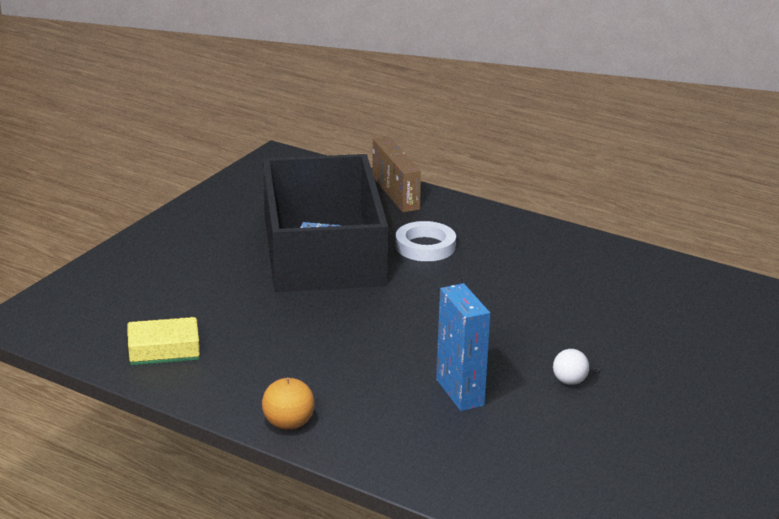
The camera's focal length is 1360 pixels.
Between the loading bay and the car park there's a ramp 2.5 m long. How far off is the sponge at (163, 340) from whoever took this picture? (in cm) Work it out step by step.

Real size ~ 11.0 cm
Opposite edges: (128, 343), (198, 338)
Apparent size = sqrt((198 - 128)**2 + (343 - 338)**2) = 70 px
Depth = focal length * real size / apparent size = 1360 * 11.0 / 70 = 213.7 cm
